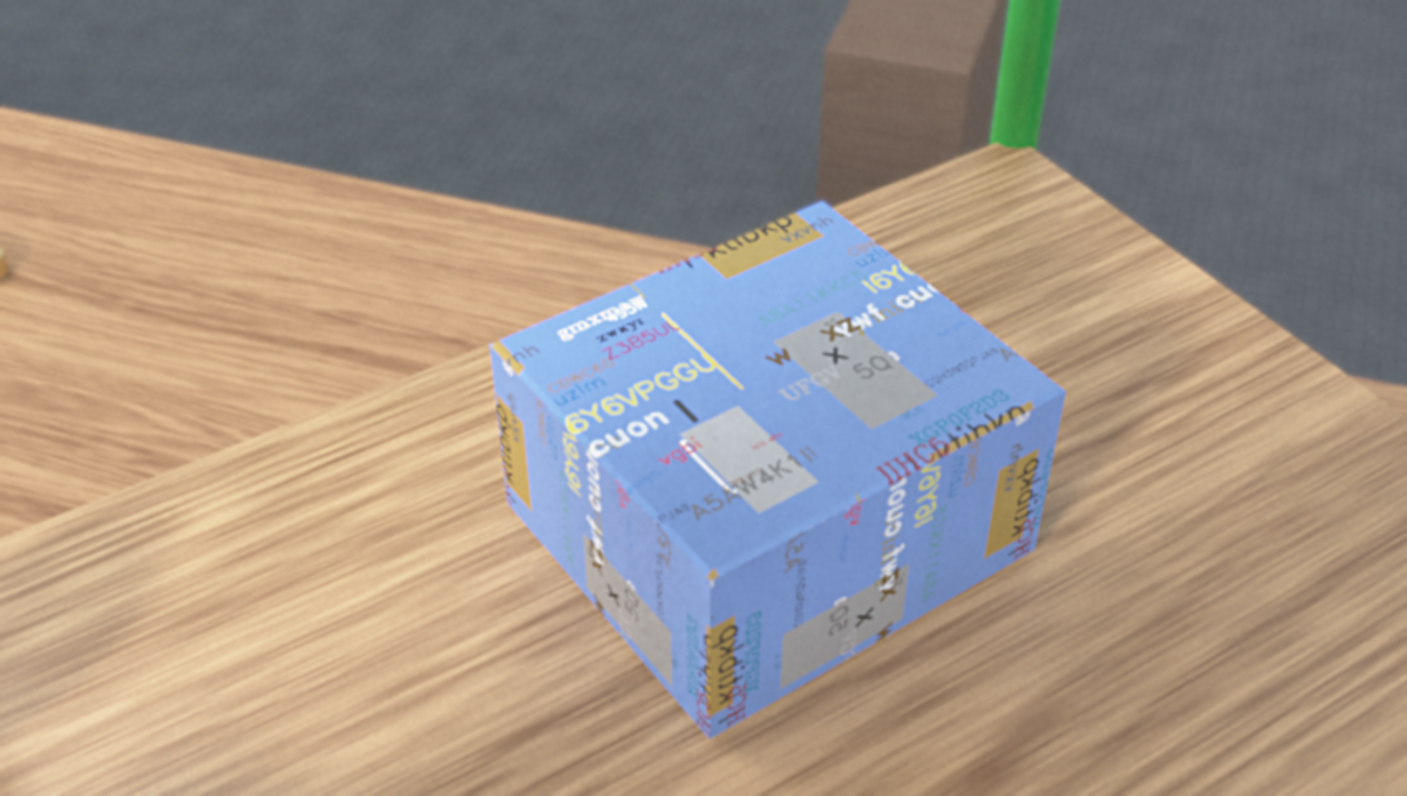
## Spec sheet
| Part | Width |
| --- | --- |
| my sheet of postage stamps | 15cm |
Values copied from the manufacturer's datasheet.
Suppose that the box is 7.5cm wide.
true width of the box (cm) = 7.5
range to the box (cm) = 23.8
